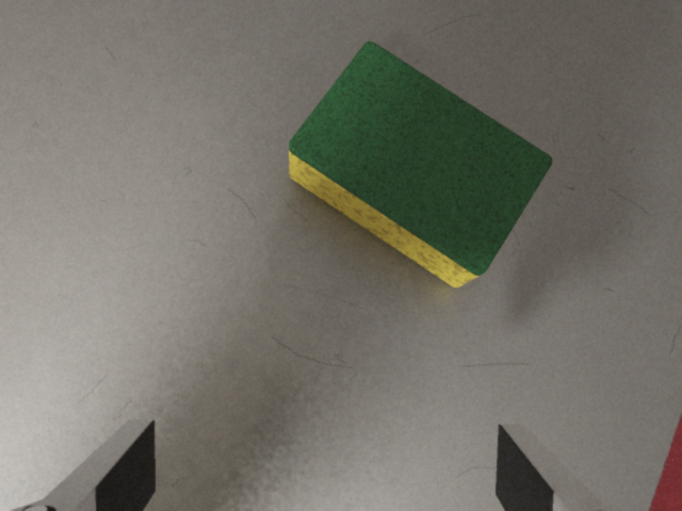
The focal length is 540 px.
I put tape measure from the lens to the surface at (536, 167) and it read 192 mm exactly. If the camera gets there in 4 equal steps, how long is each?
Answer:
48 mm
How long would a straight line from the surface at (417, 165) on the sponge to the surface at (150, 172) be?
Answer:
104 mm
